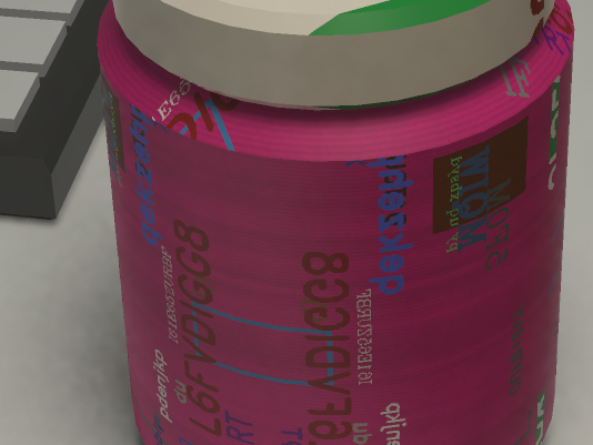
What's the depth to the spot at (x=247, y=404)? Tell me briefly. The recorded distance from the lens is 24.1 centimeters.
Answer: The distance from the camera to the spot at (x=247, y=404) is 24.1 centimeters.
